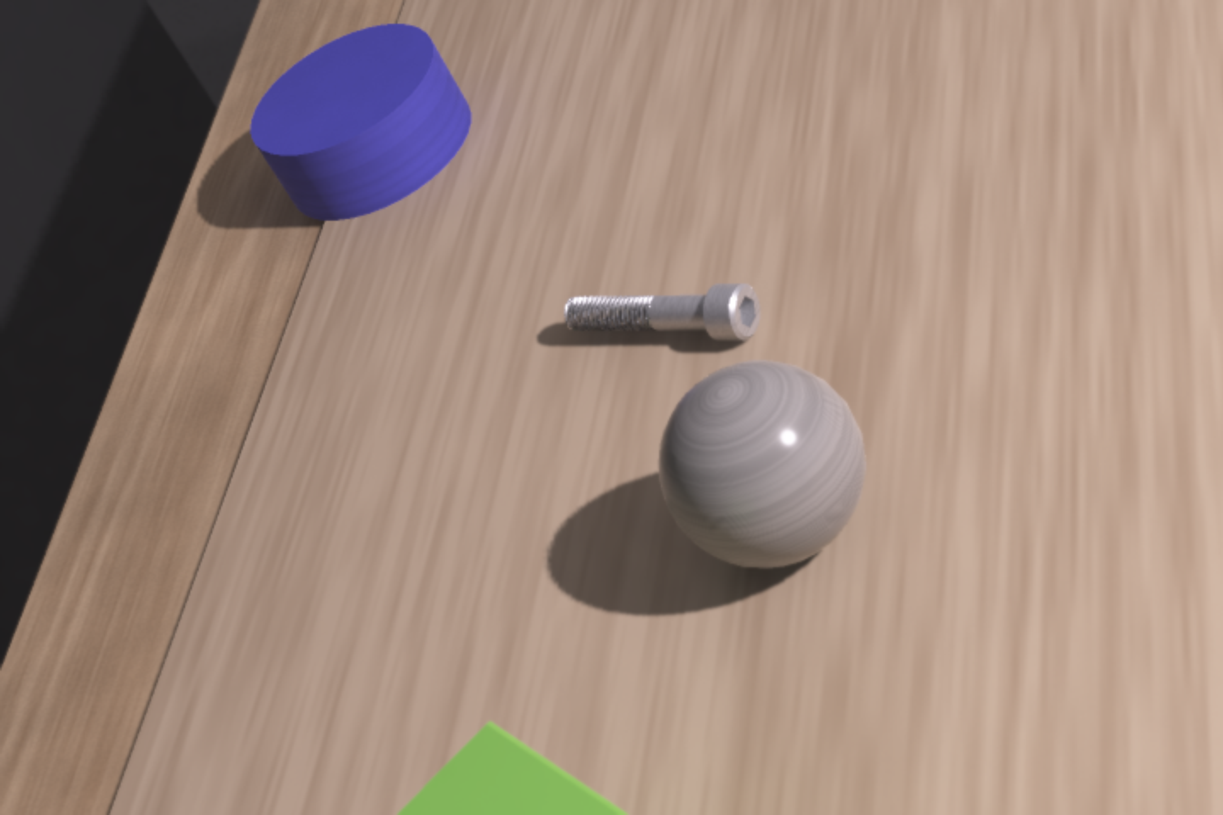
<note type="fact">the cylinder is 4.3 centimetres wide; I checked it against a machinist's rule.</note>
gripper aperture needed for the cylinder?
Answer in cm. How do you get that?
True span = 4.3 cm, as given
Answer: 4.3 cm
